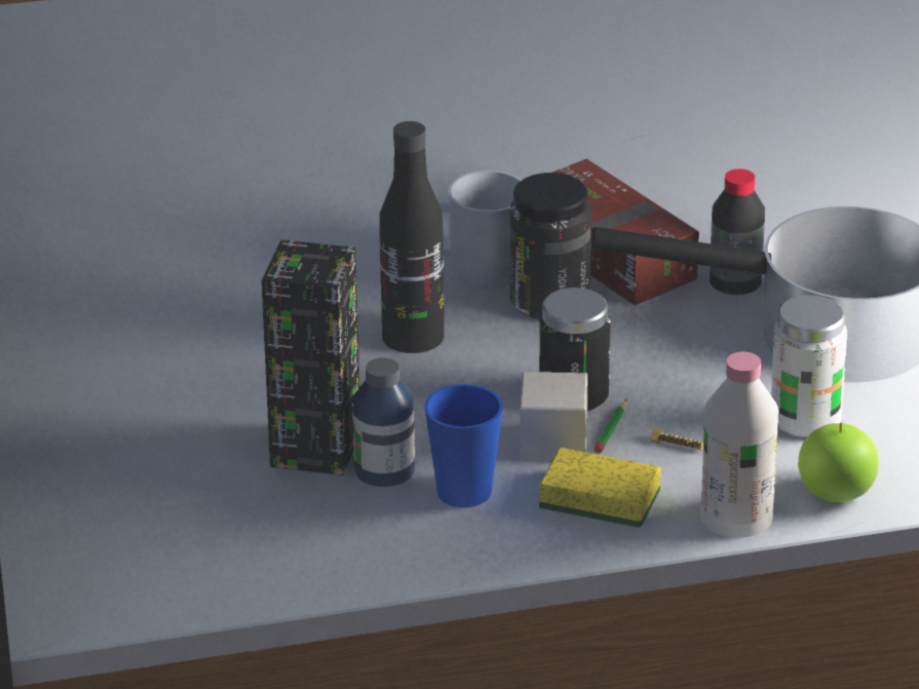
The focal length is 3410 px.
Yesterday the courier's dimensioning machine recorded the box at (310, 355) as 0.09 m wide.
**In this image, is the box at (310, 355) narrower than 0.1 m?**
Yep.

